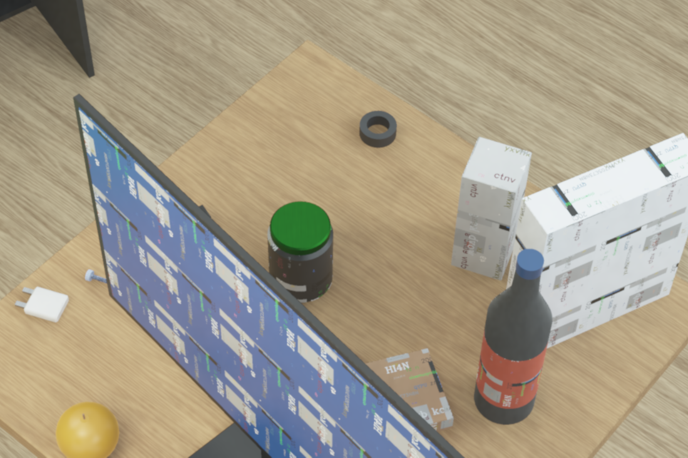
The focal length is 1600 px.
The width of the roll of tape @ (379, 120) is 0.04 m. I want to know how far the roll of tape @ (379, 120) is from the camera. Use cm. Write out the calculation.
Real size = 4.0 cm, as given
Opposite edges: (359, 129), (396, 129)
Apparent size = 396 - 359 = 37 px
Distance = focal length × real size / apparent size = 1600 × 4.0 / 37 = 173.0 cm
